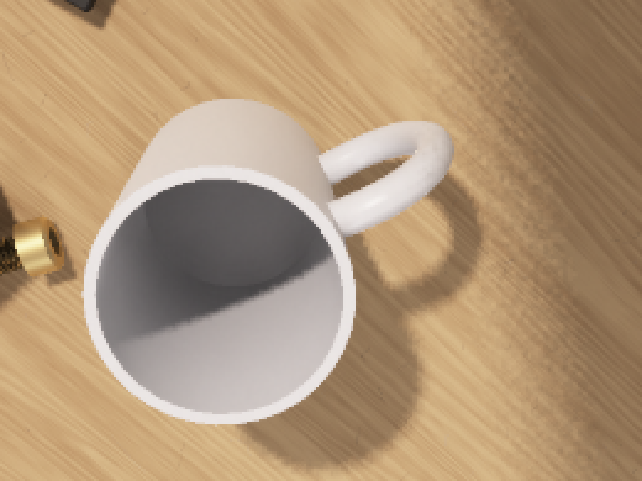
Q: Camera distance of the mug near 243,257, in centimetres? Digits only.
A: 37.6
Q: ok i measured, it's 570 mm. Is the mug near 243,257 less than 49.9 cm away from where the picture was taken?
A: no
